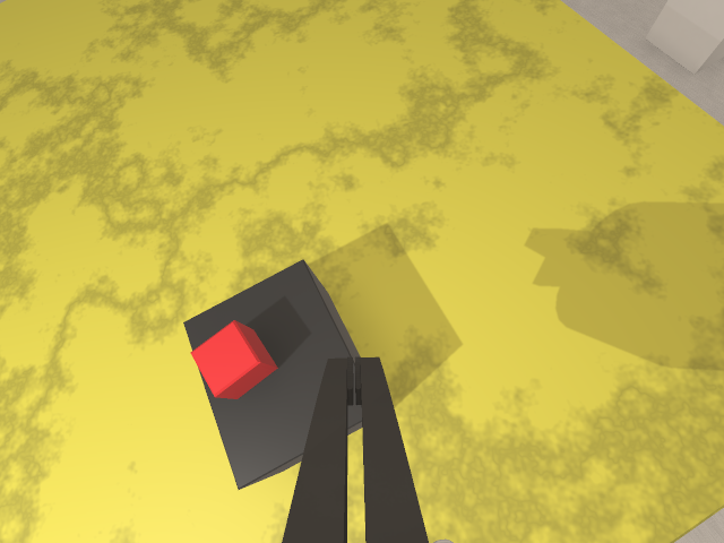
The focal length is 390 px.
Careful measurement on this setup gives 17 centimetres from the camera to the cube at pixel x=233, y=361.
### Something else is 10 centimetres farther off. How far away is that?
27 centimetres

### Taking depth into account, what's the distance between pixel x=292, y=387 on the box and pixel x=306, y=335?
about 2.6 centimetres

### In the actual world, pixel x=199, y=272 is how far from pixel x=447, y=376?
about 19.2 centimetres

